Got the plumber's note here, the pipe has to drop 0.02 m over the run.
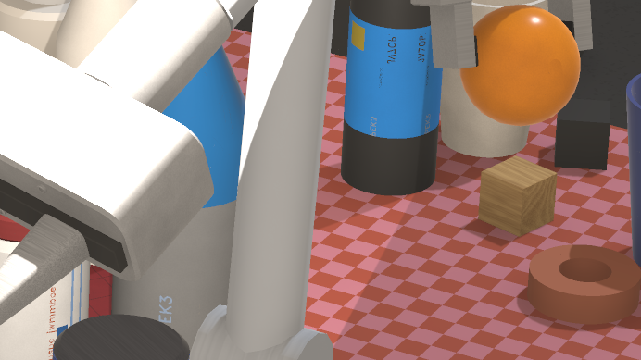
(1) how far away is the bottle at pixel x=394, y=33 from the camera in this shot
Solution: It's about 3.03 m away.
